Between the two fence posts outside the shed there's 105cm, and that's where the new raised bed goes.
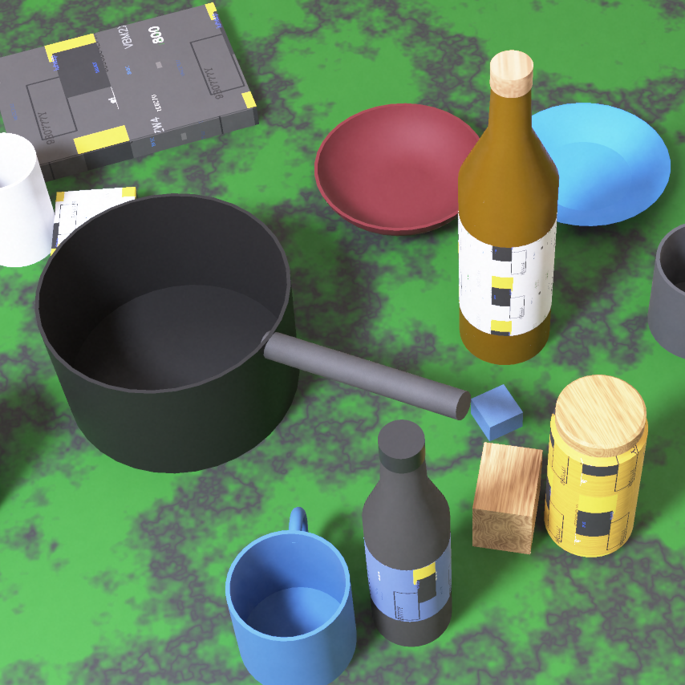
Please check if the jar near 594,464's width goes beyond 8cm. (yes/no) No
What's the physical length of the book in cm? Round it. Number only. 23
